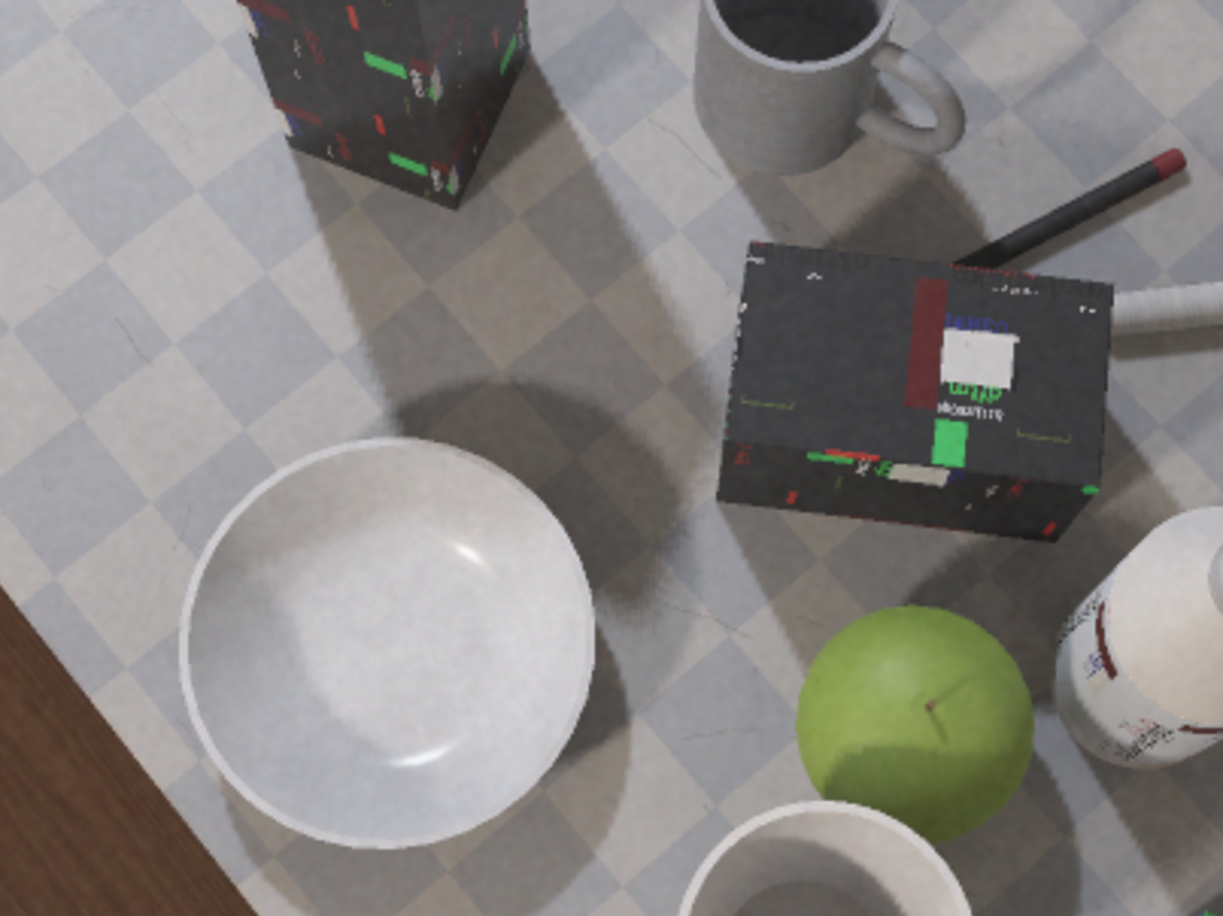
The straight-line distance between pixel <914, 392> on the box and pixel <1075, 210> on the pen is 0.134 m.
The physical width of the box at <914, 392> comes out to 0.118 m.
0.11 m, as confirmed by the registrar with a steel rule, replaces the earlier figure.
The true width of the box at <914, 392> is 0.11 m.
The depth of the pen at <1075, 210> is 0.781 m.
